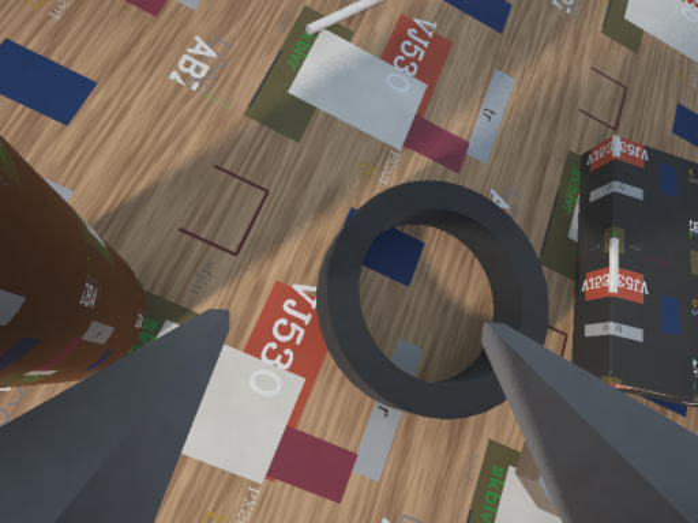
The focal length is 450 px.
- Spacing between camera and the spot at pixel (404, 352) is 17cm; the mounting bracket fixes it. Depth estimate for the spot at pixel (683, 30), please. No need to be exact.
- 25cm
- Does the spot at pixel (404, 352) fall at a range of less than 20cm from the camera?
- yes
